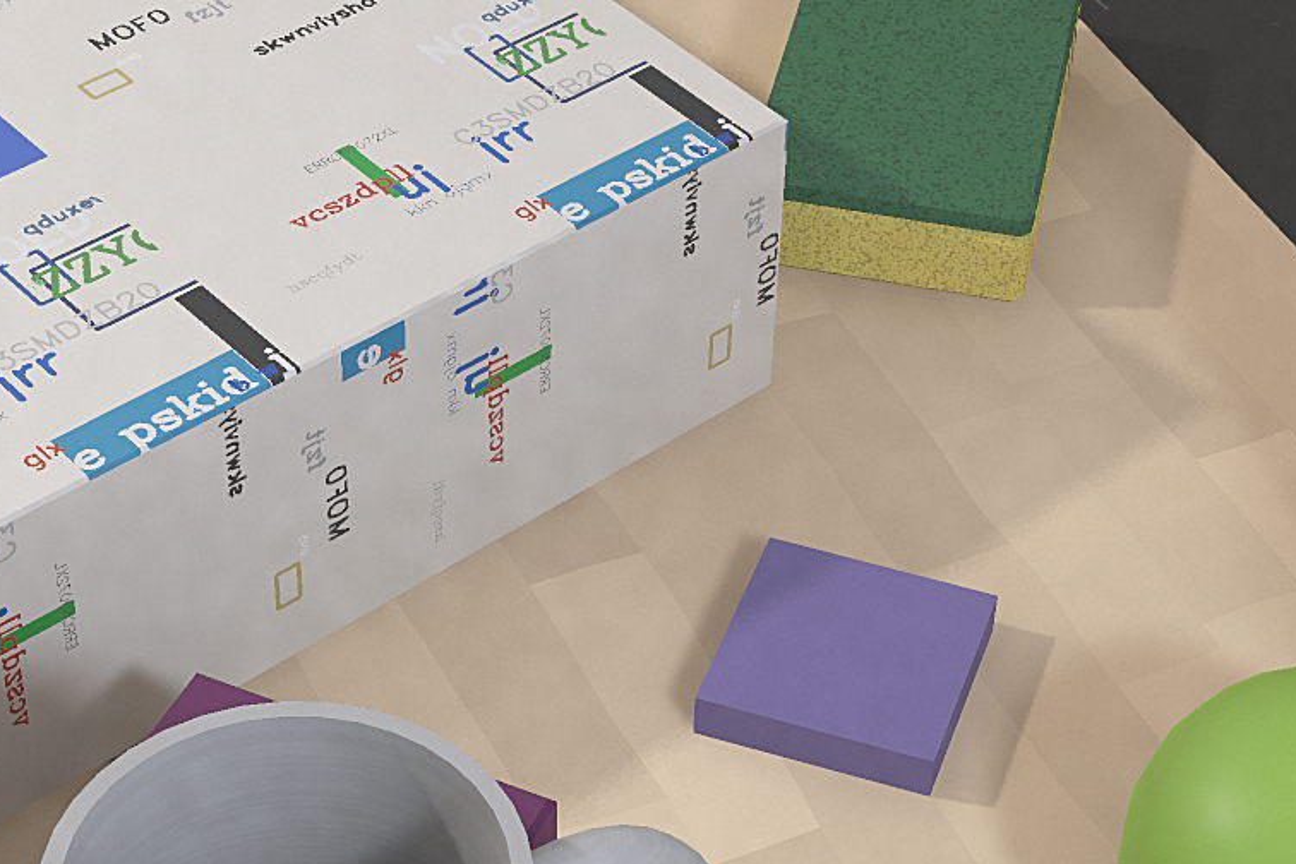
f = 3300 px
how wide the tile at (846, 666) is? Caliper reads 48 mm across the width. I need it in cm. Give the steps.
True span = 4.8 cm (your figure)
Answer: 4.8 cm
